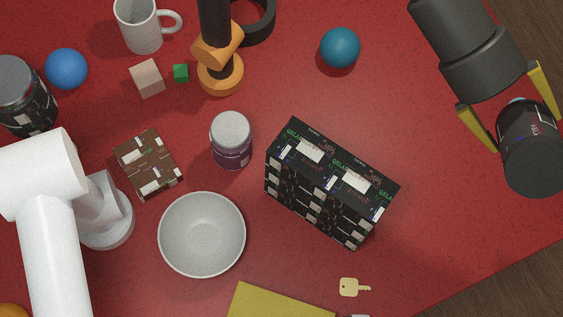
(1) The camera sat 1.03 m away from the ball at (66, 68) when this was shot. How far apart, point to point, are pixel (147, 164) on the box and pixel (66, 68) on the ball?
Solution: 0.193 m.
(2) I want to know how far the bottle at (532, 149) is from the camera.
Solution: 0.66 m.
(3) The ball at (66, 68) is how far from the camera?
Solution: 1.03 m.
